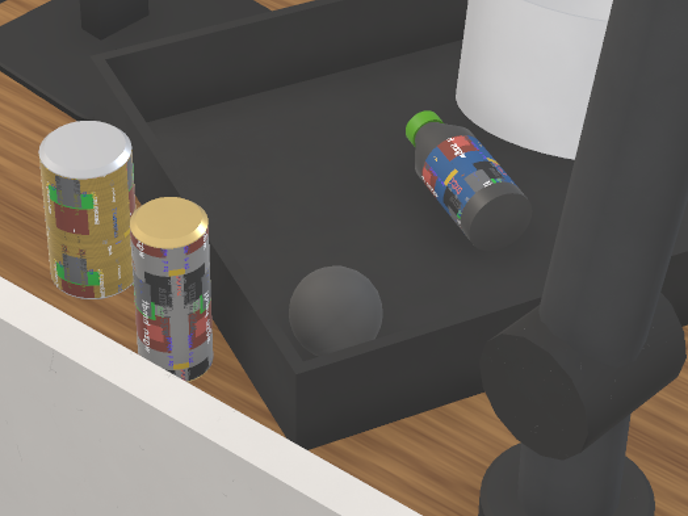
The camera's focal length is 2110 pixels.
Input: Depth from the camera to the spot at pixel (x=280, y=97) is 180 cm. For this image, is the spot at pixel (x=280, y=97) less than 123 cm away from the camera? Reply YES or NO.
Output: NO.
